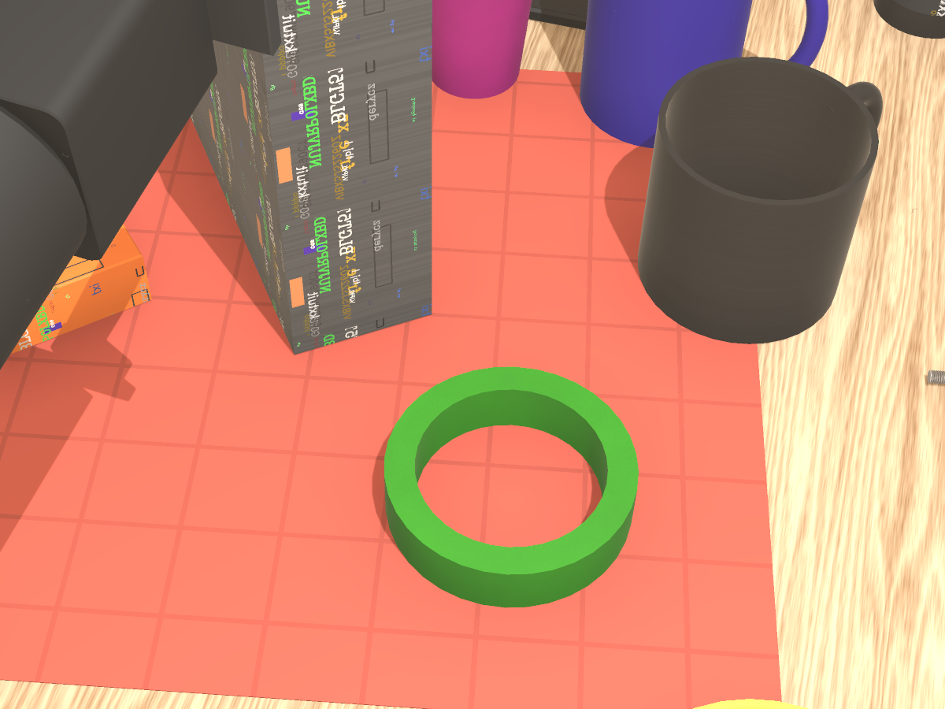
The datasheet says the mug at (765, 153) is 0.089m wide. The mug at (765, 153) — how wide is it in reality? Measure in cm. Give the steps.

True span = 8.9 cm (your figure)
So the width is 8.9 cm.
